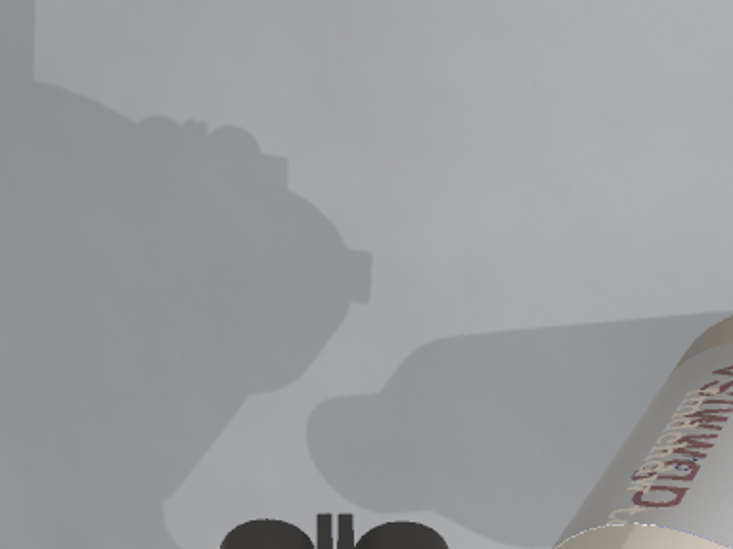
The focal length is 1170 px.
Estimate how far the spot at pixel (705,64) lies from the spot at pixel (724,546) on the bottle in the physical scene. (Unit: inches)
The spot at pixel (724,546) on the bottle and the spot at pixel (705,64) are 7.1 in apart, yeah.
7.1 in
